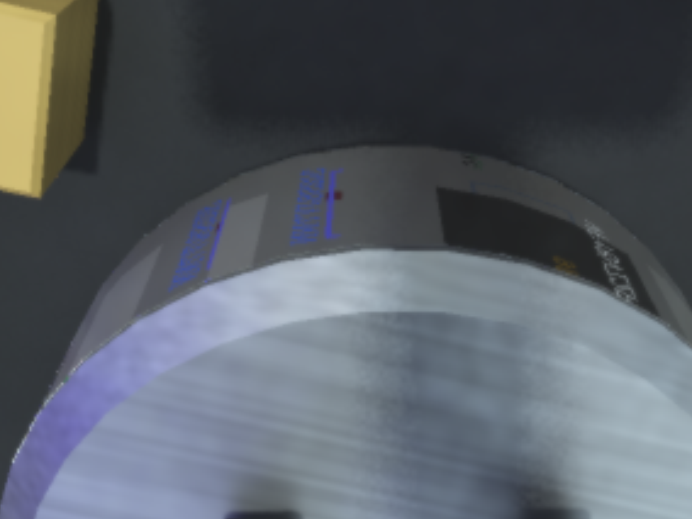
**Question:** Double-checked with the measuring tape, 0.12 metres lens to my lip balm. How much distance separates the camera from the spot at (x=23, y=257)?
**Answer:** Close to 0.126 metres.

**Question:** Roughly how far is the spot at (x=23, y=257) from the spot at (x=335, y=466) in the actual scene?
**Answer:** Just about 0.053 metres.

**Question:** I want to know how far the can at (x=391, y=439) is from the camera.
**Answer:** That's 0.094 metres.

